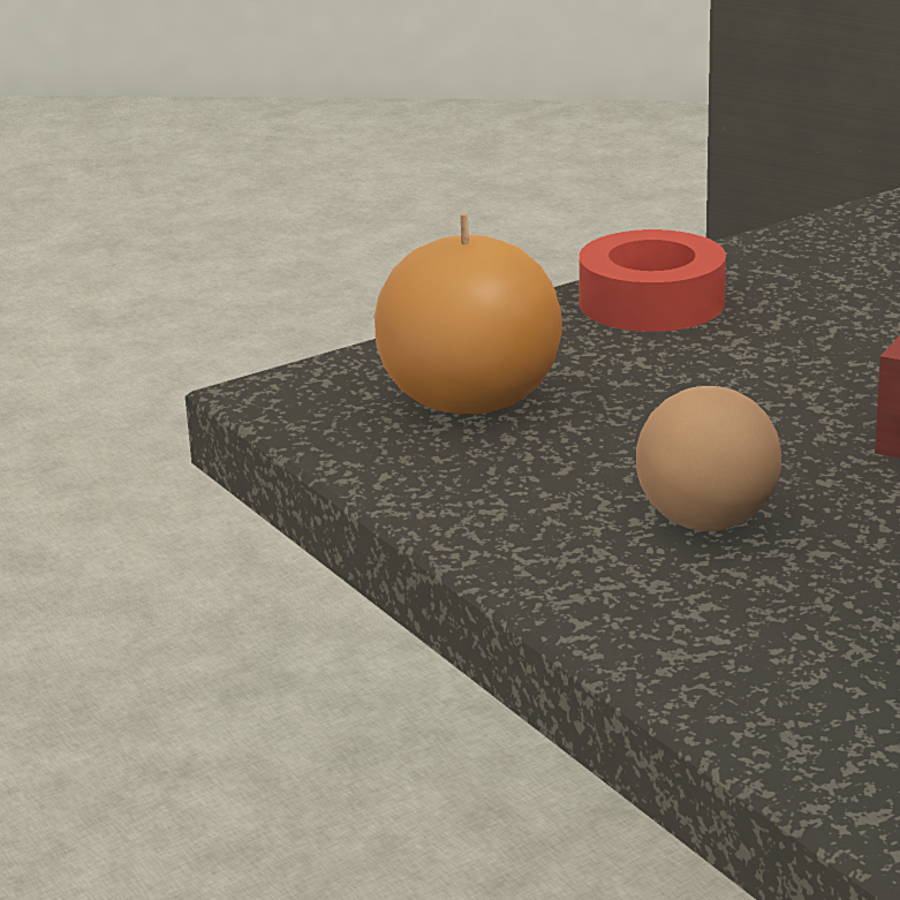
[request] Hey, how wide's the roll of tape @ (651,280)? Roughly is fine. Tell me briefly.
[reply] 5 cm wide.
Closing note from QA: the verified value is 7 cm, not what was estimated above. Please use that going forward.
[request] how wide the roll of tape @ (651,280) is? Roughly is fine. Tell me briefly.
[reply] 7 cm, as you mentioned.
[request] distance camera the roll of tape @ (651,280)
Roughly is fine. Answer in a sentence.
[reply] That's 102 cm.
